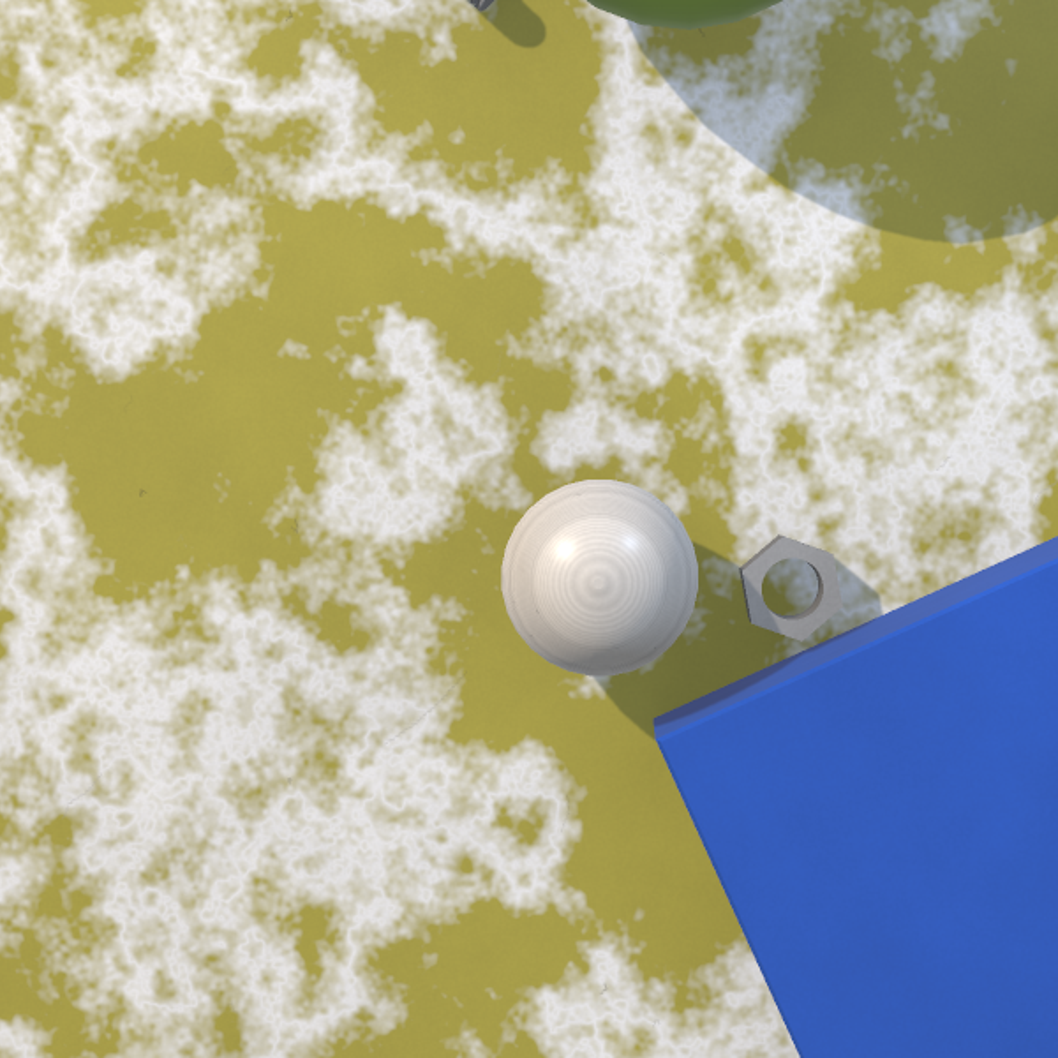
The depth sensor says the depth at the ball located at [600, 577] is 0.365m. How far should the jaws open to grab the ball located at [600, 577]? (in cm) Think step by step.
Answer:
Depth: about 36.5 cm (given)
Opposite edges: (501, 577), (697, 577)
Size in the image = 697 - 501 = 196 px
Focal length: about 1850 px
True size = depth * size in the image / focal length = 36.5 * 196 / 1850 = 3.9 cm
